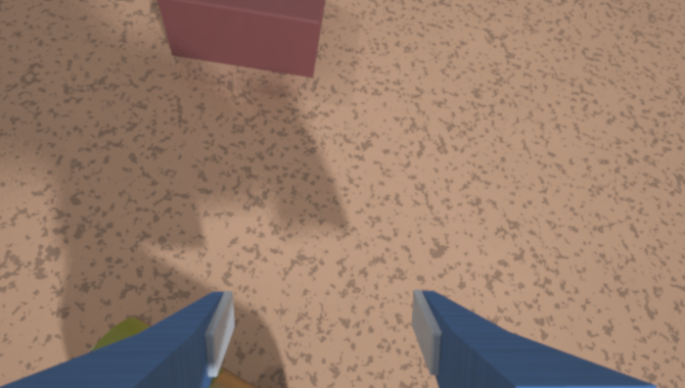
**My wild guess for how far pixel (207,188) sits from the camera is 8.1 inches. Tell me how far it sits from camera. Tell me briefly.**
6.8 inches, roughly.

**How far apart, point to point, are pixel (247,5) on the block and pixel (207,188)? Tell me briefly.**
Close to 3.1 inches.

